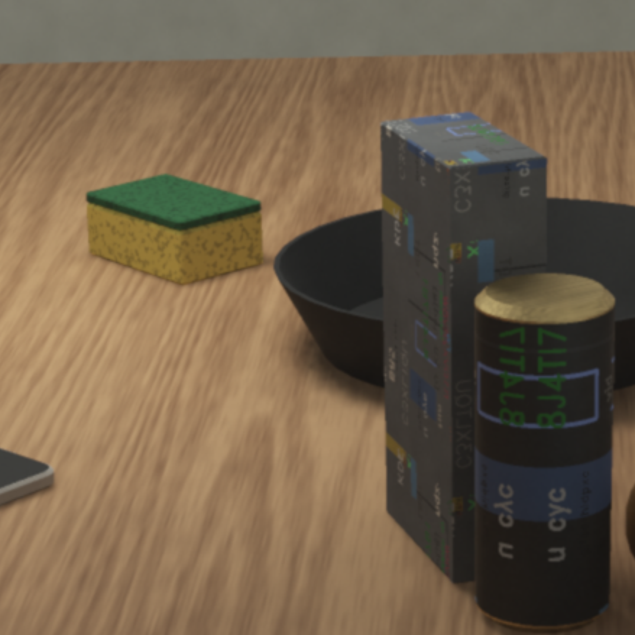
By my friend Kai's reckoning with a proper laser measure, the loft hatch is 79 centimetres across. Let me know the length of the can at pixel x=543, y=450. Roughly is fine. 14 centimetres
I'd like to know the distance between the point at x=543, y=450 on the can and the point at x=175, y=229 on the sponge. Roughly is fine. 52 centimetres
